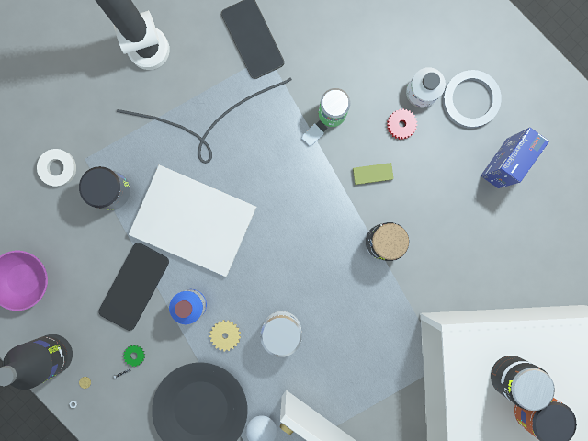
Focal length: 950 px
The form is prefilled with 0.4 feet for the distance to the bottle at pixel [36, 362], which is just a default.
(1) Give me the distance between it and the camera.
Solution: 5.2 feet
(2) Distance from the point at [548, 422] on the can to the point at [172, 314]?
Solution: 2.2 feet
